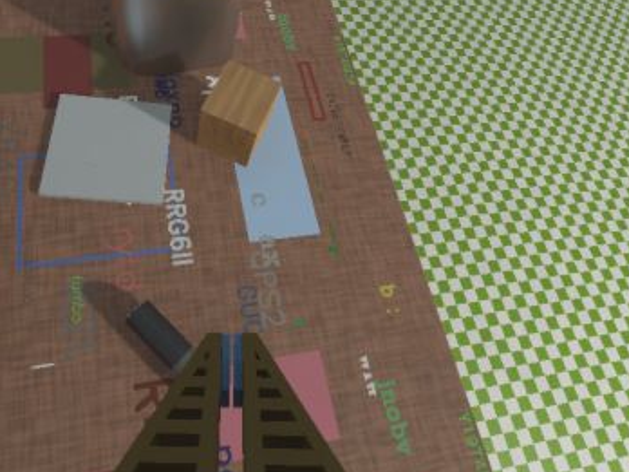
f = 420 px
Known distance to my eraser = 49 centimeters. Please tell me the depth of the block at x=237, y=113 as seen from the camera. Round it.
21 centimeters

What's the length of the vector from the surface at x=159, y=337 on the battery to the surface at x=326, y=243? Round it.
10 centimeters

